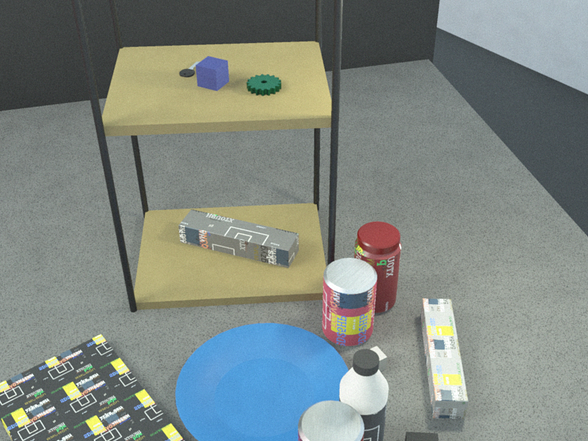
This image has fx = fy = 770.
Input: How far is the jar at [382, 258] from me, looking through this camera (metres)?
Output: roughly 1.076m
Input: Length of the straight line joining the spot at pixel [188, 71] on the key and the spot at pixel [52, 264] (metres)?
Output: roughly 0.407m
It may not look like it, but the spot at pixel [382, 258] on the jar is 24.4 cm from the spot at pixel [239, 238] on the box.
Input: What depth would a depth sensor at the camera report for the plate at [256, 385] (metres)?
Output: roughly 1.009m
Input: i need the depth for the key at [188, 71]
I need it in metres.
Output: roughly 1.05m
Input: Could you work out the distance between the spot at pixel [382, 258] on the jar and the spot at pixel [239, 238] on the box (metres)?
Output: 0.244m
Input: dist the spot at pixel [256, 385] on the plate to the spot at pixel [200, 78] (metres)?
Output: roughly 0.411m
